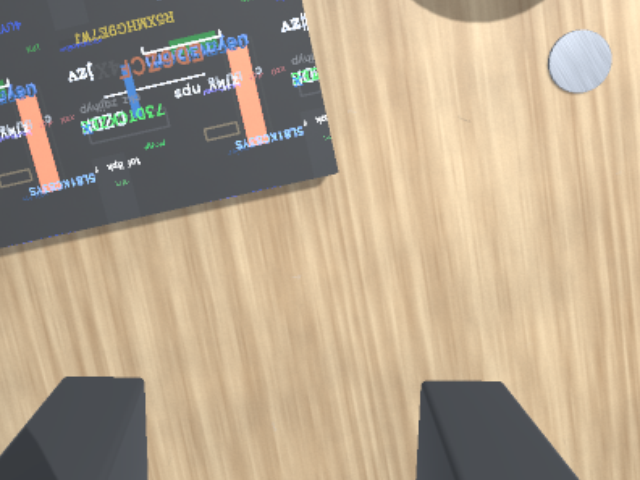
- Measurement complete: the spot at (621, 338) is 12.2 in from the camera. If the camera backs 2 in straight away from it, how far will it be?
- That would be 14.2 in.
